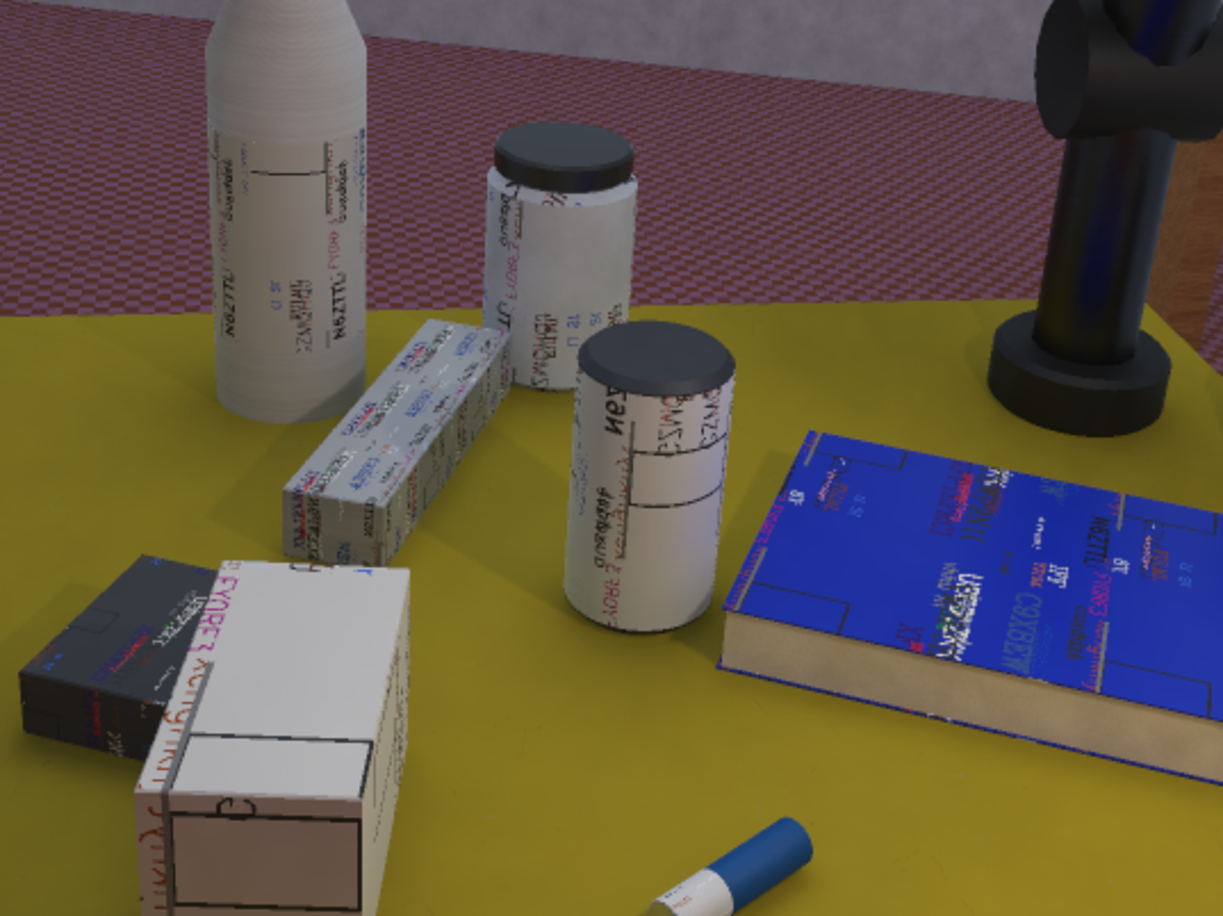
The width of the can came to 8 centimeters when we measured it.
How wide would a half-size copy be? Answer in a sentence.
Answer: That would be 4 centimeters.
